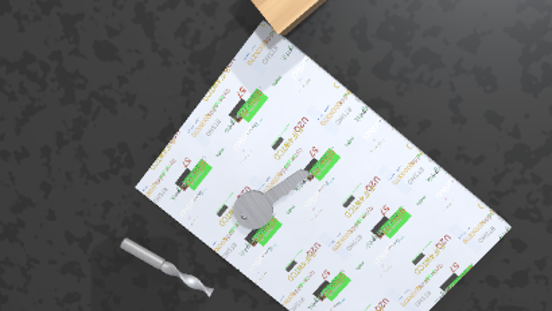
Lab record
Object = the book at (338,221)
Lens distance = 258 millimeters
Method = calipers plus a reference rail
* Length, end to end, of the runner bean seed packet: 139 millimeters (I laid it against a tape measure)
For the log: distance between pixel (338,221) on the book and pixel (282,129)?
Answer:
~49 millimeters.
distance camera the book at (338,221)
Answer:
258 millimeters.
